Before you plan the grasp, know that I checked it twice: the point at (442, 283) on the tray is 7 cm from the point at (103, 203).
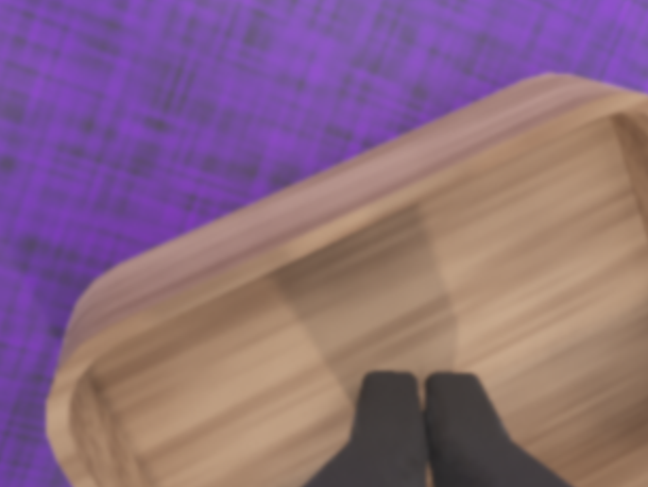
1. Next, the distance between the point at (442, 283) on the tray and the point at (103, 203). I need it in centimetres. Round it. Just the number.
7
